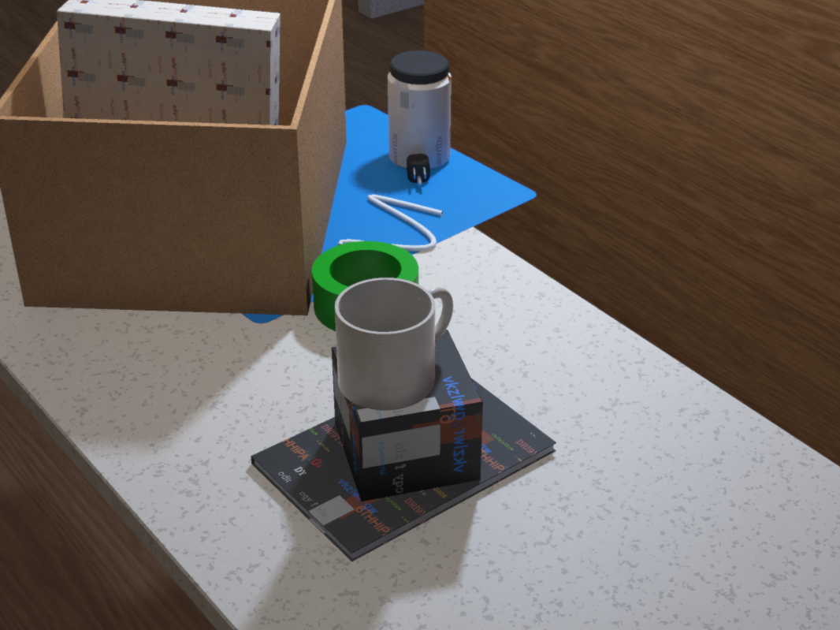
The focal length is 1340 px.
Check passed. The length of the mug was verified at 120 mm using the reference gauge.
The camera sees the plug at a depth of 1732 mm.
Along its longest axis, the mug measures 120 mm.
